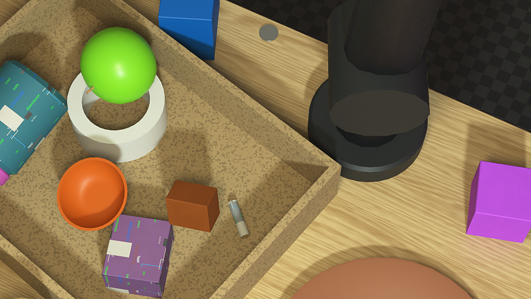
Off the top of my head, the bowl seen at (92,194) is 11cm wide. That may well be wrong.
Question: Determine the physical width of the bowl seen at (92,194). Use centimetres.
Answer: 8 centimeters

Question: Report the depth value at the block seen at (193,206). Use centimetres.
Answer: 124 centimeters

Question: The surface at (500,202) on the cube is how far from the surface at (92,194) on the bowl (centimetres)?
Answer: 44 centimeters

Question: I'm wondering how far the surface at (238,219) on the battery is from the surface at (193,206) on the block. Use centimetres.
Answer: 9 centimeters

